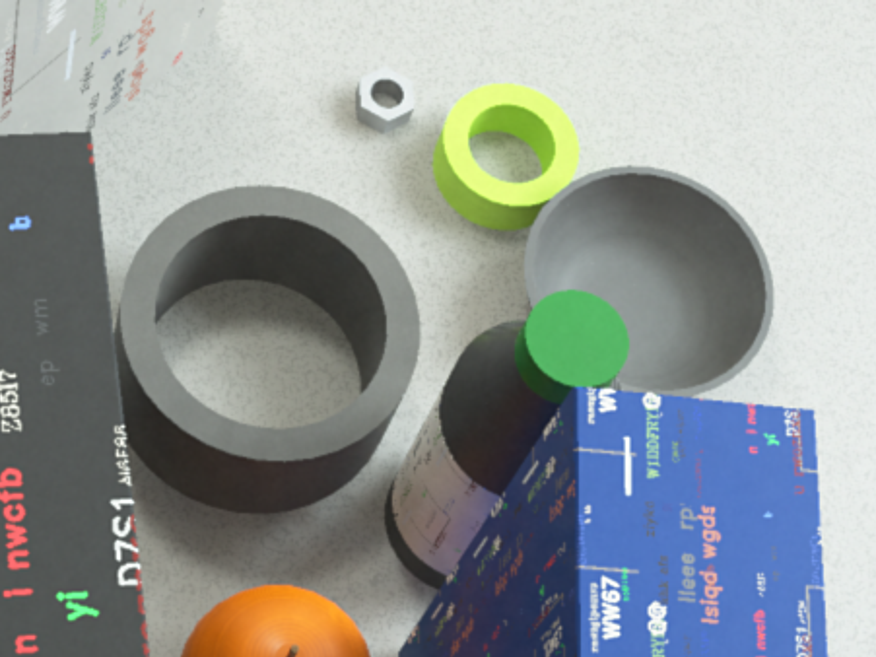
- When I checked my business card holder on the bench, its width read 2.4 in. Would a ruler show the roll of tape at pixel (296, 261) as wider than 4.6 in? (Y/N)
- N.
